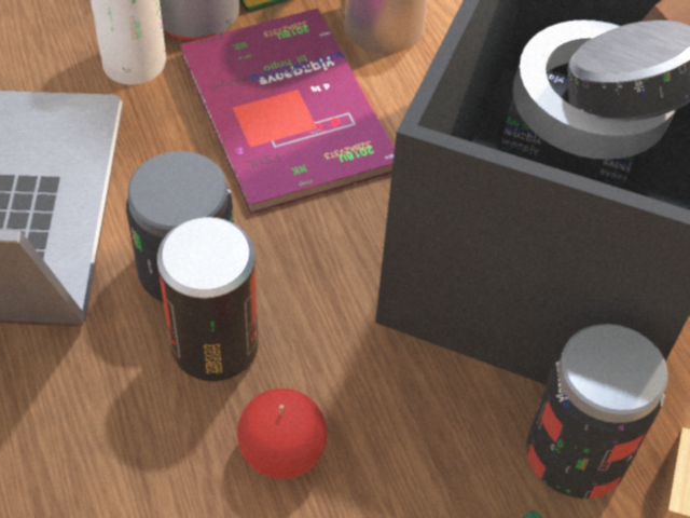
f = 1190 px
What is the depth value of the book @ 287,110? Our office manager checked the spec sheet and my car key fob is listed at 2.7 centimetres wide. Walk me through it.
Actual size ≈ 13.4 cm
Edges: (218, 138), (354, 78)
Apparent size = √((354 − 218)² + (138 − 78)²) = 149 px
Depth = focal length × actual size ÷ apparent size = 1190 × 13.4 ÷ 149 = 107.0 cm
